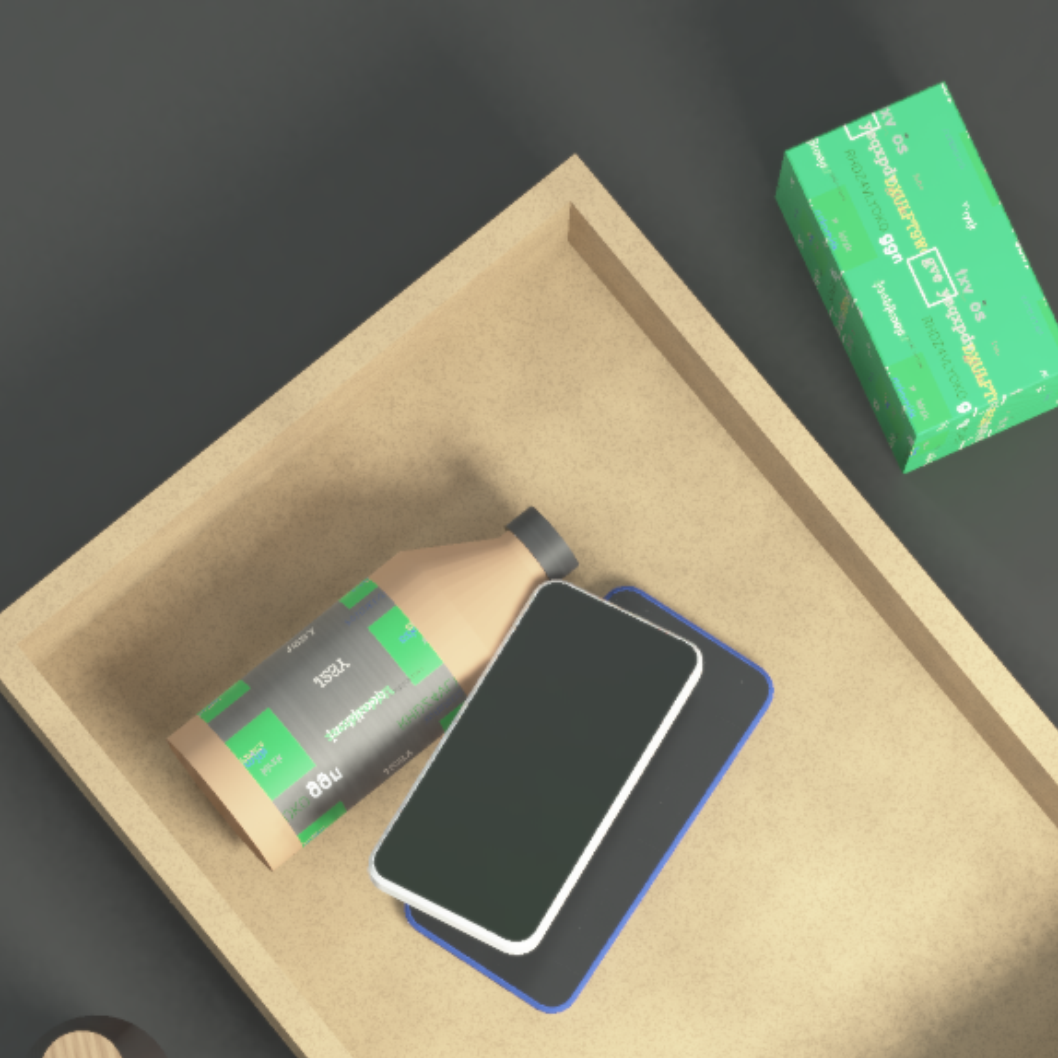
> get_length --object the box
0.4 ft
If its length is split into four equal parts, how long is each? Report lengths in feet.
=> It works out to 0.1 ft.
